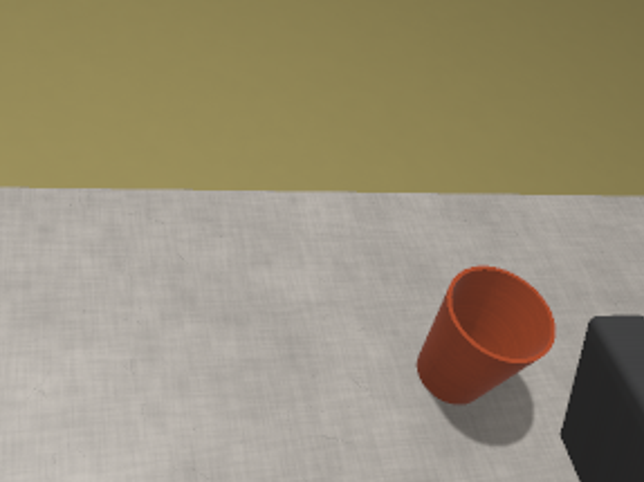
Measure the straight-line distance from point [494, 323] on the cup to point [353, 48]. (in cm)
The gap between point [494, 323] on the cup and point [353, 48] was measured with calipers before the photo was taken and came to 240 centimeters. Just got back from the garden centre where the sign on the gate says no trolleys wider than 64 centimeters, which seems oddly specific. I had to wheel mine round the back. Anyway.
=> 240 centimeters
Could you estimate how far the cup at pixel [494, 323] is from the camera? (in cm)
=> 63.1 centimeters
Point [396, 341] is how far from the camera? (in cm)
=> 65 centimeters
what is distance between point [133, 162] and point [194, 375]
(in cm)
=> 170.9 centimeters
